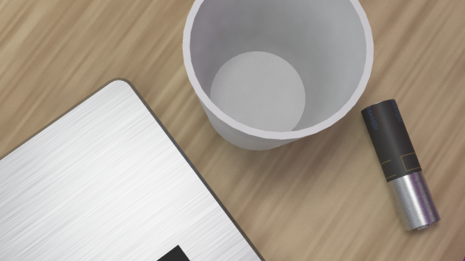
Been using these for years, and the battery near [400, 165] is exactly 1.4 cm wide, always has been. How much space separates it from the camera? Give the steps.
True size = 1.4 cm (your figure)
Endpoints: (383, 172), (417, 159)
Size in pixels = sqrt((417 - 383)^2 + (172 - 159)^2) = 36 px
Focal length: about 780 px
Distance = focal length * true size / size in pixels = 780 * 1.4 / 36 = 30.3 cm
